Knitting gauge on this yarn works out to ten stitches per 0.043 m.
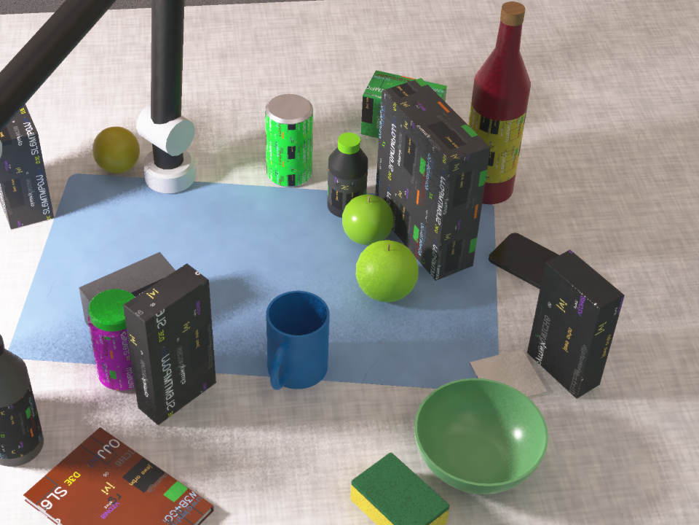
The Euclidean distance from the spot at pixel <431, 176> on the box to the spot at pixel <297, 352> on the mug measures 0.3 m.
